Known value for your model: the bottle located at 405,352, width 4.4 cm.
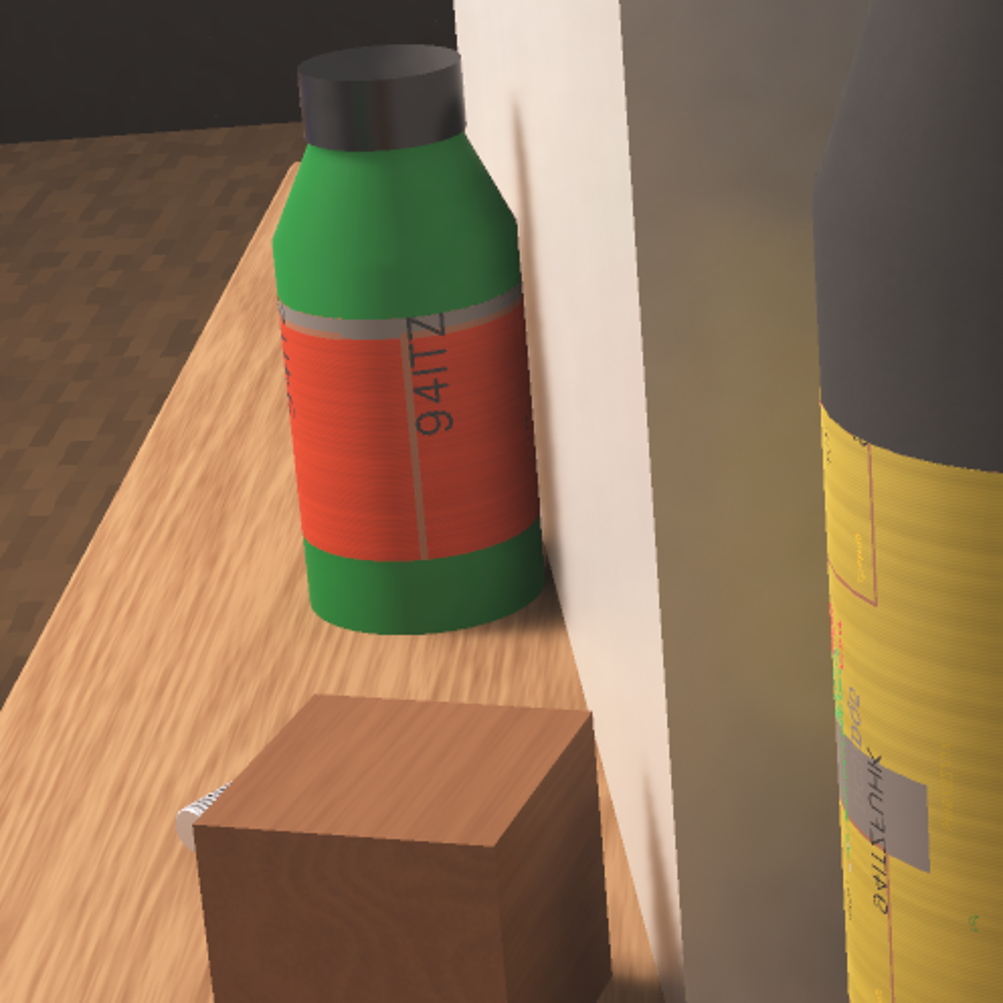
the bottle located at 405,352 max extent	10.8 cm
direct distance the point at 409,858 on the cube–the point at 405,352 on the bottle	17.1 cm
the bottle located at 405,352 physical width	4.4 cm
